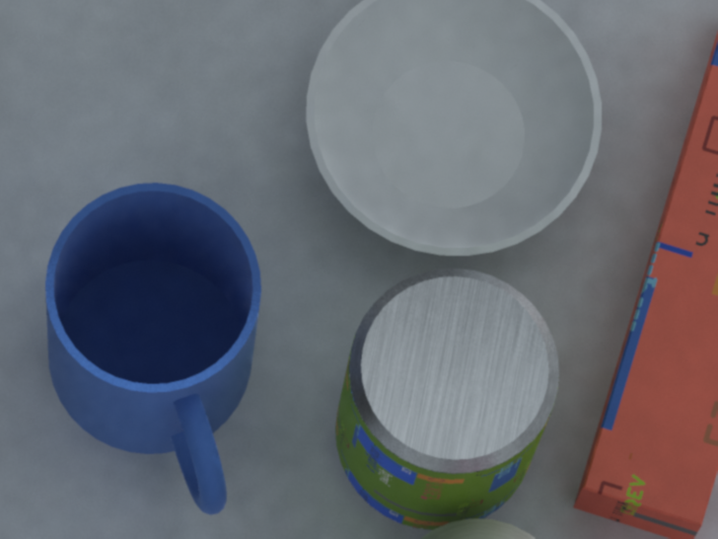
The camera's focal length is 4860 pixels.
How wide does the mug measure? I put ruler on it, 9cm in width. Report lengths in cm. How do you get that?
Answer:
Actual size ≈ 9.0 cm (as stated)
There's nothing to calculate: the width is 9.0 cm.
